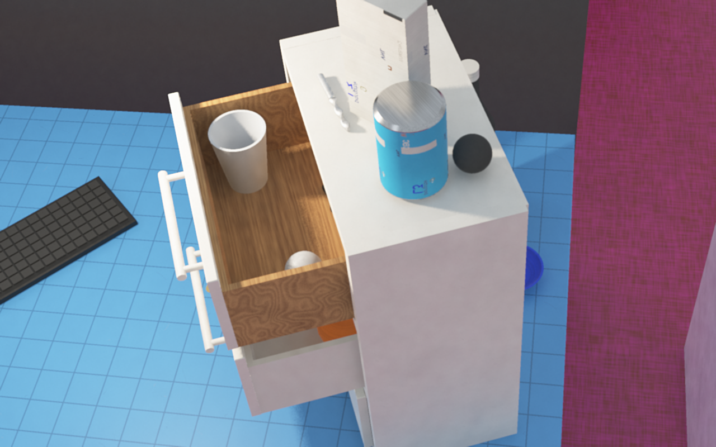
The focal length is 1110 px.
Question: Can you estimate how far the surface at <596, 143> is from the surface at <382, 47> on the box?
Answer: ~1635 millimeters

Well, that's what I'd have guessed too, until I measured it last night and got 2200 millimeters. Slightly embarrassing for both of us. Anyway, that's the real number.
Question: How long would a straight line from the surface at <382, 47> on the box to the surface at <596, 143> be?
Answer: 2200 millimeters

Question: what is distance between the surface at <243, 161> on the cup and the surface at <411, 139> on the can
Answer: ~418 millimeters

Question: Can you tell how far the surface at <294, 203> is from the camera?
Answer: ~1867 millimeters

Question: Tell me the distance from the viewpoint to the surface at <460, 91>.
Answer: ~1723 millimeters

